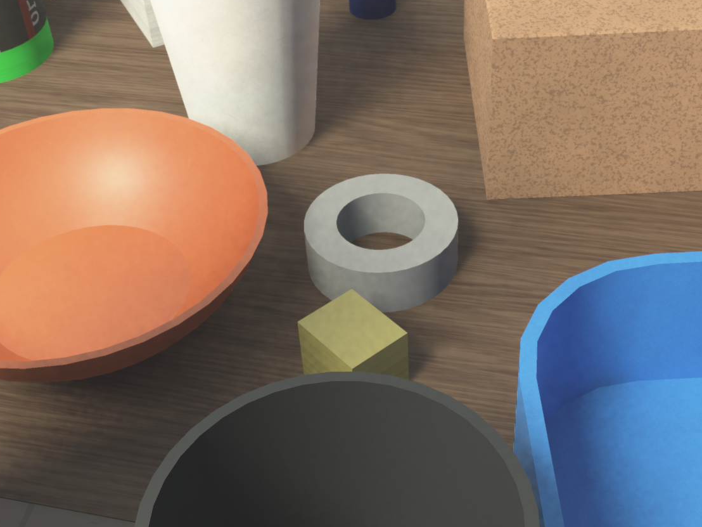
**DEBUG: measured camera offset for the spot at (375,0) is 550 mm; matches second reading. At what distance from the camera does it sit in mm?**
I'll go with the given 550 mm.

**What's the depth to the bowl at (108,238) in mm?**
433 mm.

